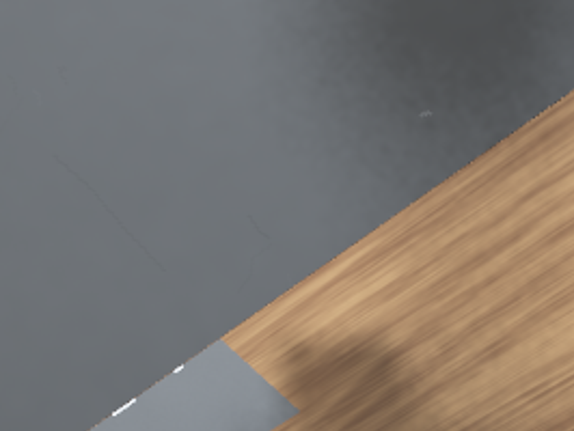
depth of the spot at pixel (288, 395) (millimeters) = 151
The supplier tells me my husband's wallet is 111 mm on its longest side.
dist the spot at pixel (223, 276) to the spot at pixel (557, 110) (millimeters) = 62
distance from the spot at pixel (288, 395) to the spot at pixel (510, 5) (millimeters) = 80
